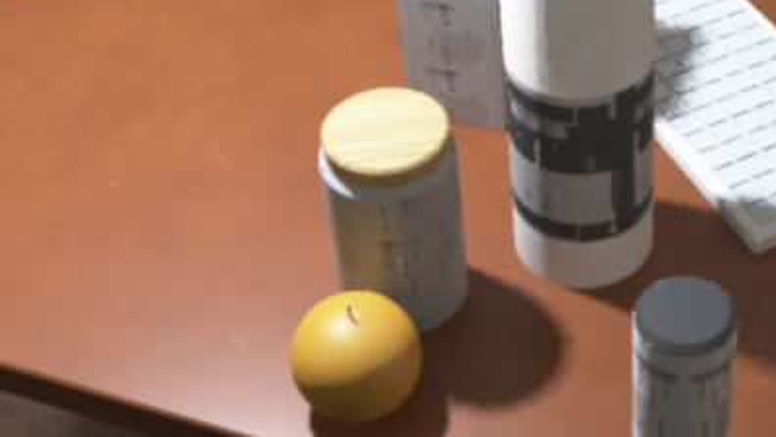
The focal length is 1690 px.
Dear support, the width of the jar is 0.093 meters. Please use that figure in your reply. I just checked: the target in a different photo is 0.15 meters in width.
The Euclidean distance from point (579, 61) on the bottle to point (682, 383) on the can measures 0.231 meters.
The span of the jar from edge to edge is 0.093 meters.
